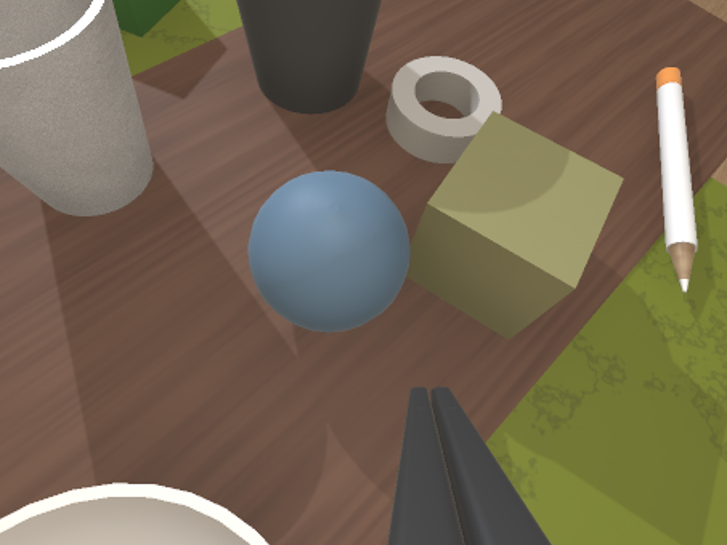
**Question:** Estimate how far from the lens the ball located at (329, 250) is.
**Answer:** around 5.2 inches

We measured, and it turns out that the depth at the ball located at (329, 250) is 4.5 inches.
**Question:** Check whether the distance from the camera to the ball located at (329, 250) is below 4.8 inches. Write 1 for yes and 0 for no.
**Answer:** 1

